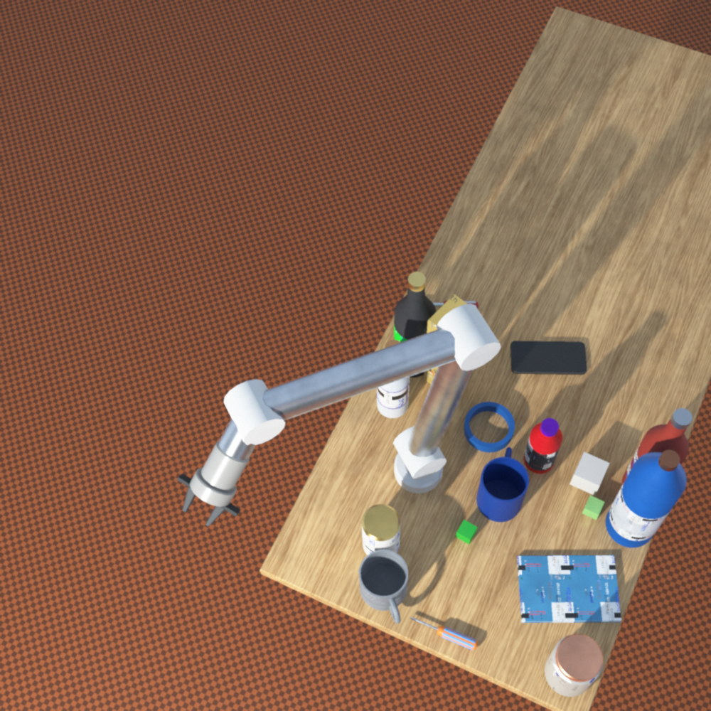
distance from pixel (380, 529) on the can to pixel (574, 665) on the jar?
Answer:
1.2 ft
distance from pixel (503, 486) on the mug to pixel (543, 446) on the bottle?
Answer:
0.4 ft
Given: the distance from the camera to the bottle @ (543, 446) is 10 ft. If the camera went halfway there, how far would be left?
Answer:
5 ft
